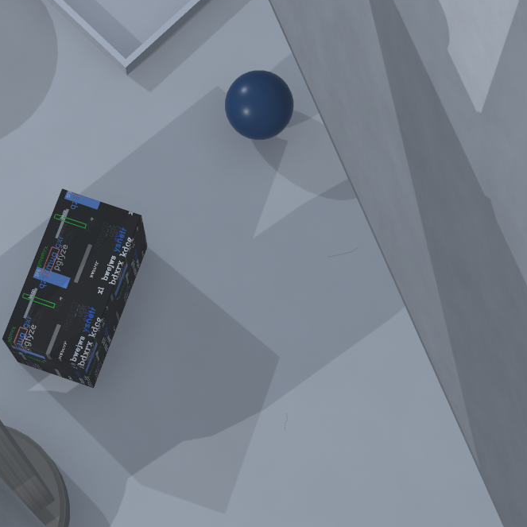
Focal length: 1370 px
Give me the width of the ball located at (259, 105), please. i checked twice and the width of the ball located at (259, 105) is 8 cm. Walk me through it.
Physical size ≈ 8.0 cm (your figure)
Answer: 8.0 cm
